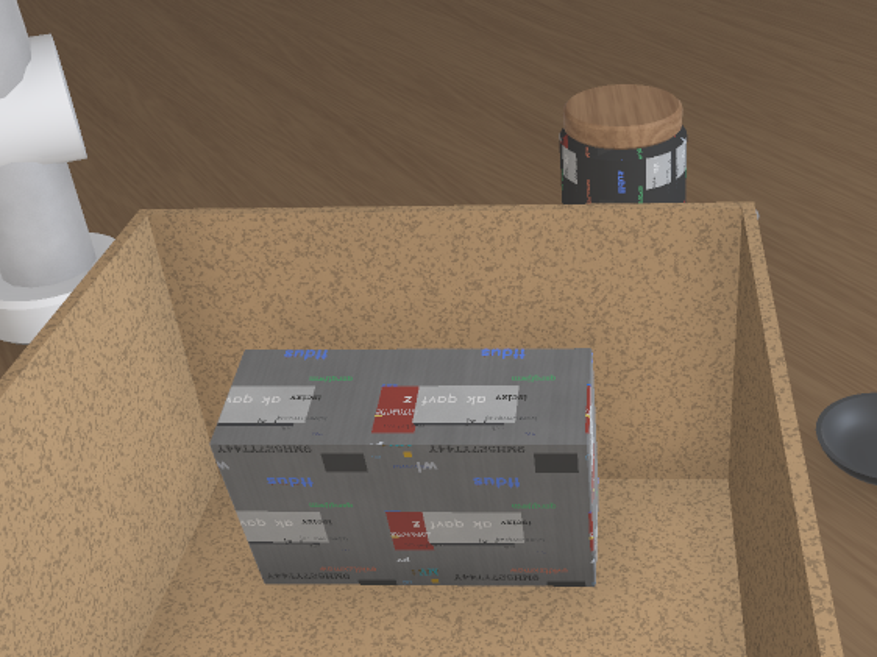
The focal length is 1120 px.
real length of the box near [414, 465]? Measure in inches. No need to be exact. 7 inches.
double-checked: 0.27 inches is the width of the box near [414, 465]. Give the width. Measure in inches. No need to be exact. It looks closer to 5 inches, so I'd double-check that 0.27 inches.
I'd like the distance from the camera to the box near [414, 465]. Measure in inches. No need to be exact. 20 inches.
